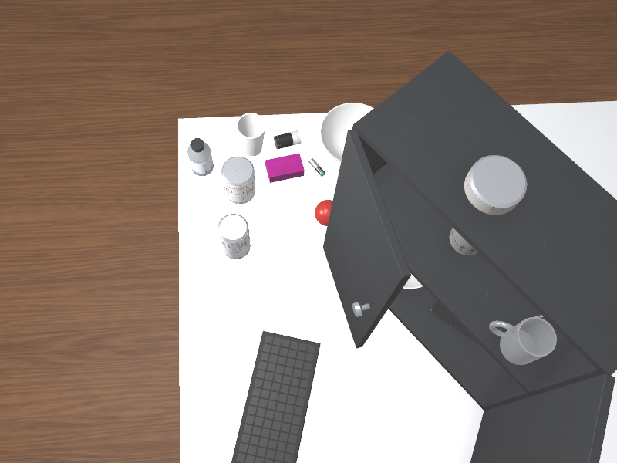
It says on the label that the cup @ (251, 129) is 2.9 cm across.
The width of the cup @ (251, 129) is 2.9 cm.
